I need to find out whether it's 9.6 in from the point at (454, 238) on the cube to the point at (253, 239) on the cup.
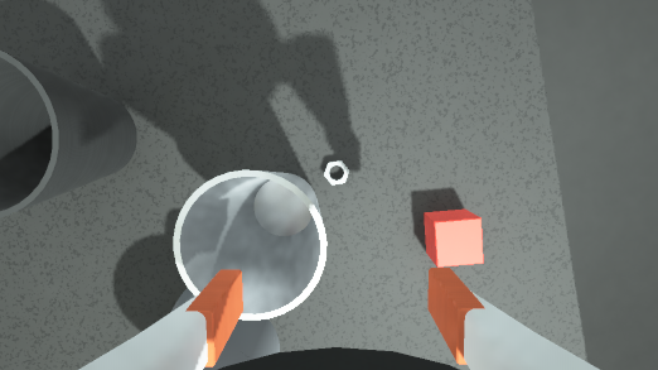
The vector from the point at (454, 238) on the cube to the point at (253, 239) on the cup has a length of 5.2 in.
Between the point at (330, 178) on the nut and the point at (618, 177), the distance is 41.5 in.
